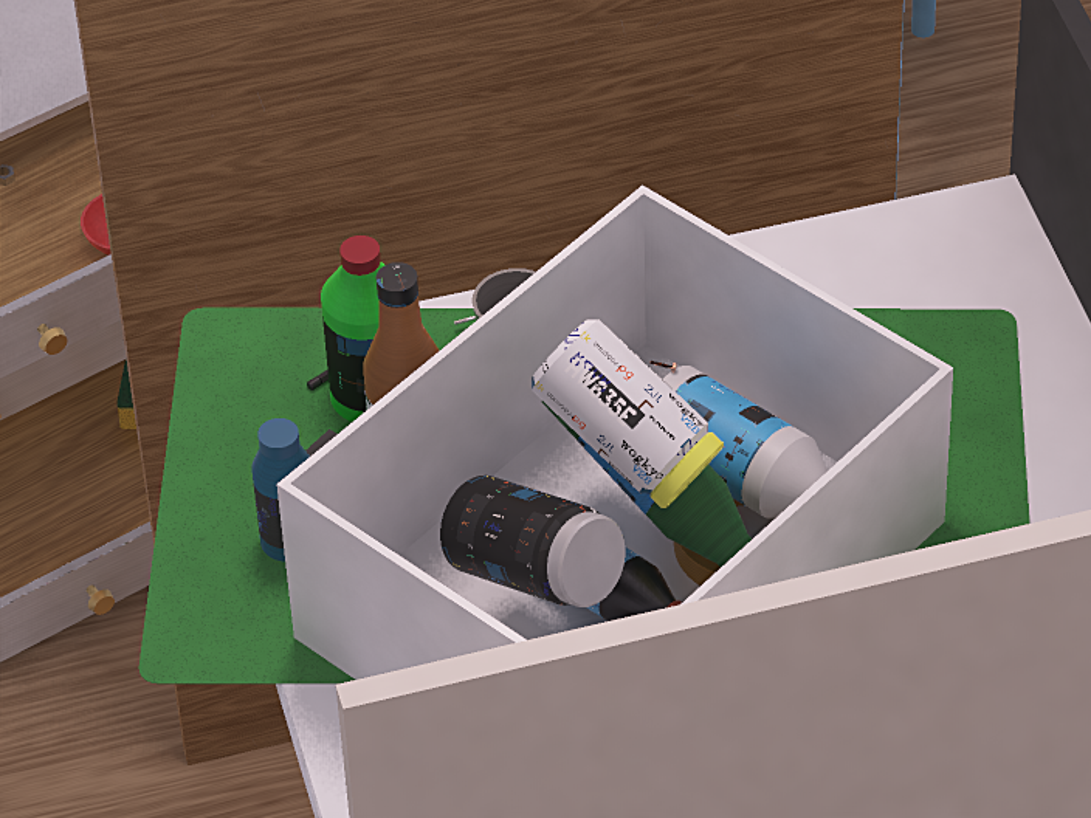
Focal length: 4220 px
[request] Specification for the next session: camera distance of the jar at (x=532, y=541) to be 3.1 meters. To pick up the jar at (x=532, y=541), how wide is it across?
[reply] 0.07 meters
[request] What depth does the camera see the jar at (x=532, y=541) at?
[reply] 3 meters
